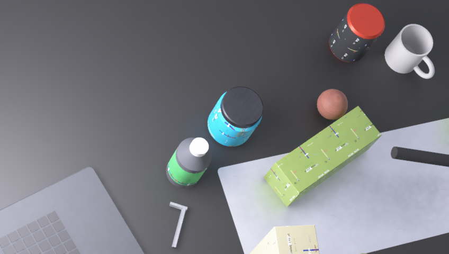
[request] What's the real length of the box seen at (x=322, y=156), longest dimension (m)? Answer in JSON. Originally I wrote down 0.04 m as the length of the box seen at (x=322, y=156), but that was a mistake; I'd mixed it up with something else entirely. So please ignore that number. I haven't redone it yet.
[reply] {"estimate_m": 0.22}
